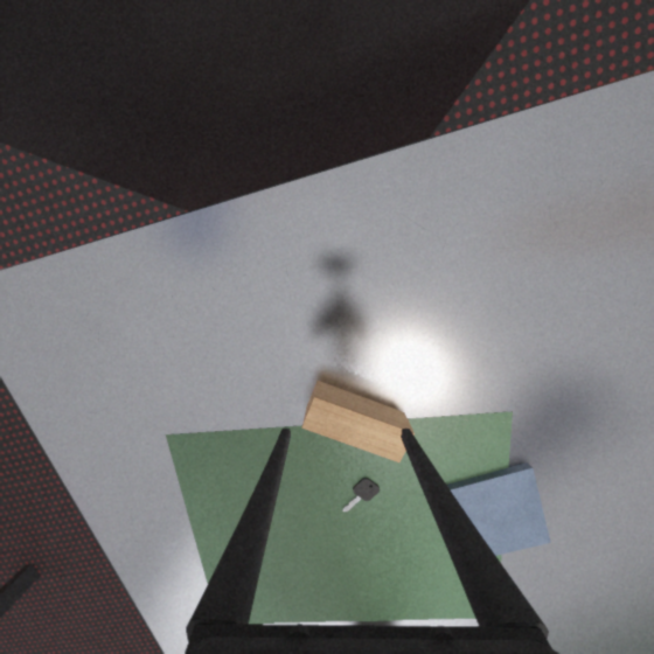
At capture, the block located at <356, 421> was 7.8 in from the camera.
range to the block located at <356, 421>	7.8 in.
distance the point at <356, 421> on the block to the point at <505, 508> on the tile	7.1 in.
